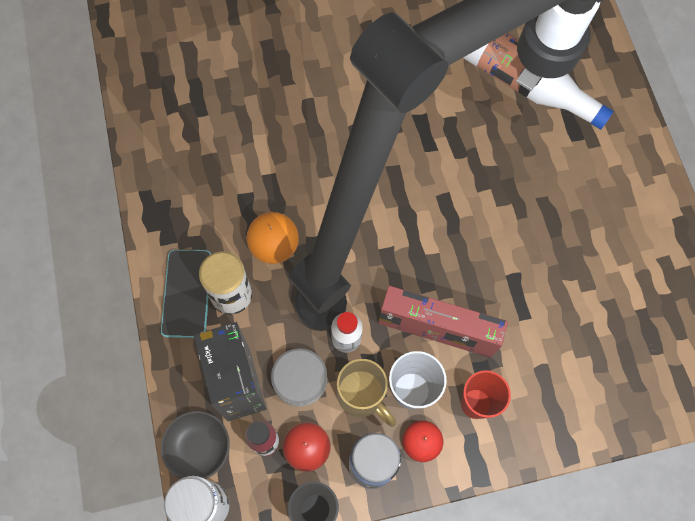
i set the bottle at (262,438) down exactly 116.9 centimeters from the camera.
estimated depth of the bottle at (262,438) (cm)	116.9
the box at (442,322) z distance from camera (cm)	126.7
